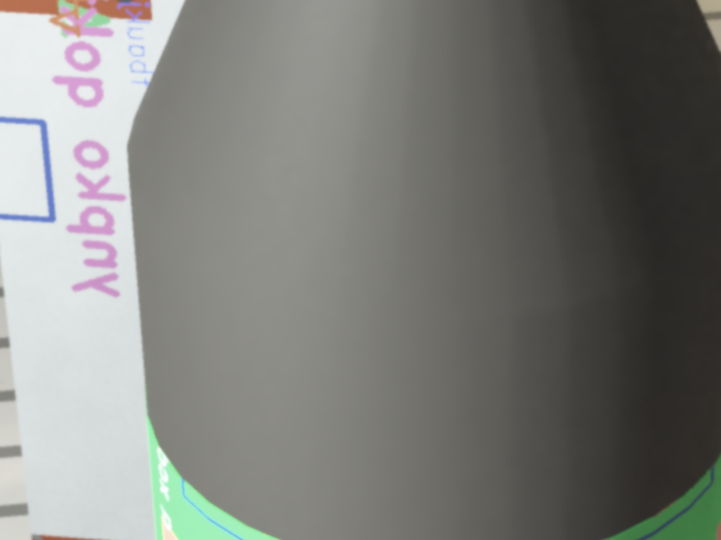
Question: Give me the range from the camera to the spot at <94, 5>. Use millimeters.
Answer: 477 mm

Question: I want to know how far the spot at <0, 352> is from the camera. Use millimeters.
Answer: 651 mm

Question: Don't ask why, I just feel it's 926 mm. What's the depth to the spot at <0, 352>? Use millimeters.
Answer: 651 mm

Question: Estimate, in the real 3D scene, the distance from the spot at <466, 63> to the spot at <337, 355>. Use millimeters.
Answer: 37 mm

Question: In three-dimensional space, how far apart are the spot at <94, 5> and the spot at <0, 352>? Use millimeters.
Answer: 188 mm

